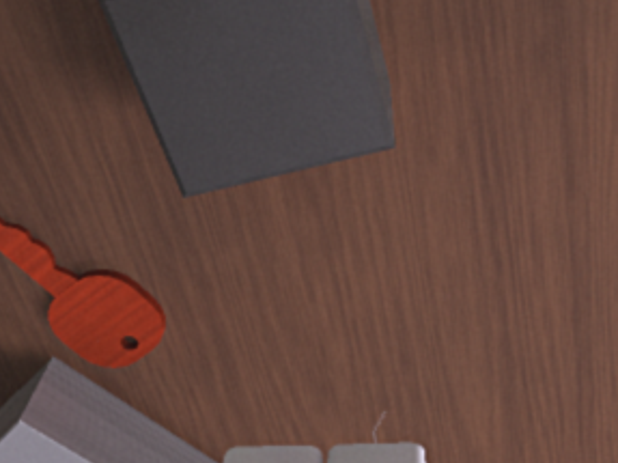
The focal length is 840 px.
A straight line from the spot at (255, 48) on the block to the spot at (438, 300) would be 8.3 centimeters long.
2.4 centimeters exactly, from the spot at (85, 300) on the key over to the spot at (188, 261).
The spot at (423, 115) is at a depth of 17 centimeters.
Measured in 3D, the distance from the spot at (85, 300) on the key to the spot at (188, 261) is 2.4 centimeters.
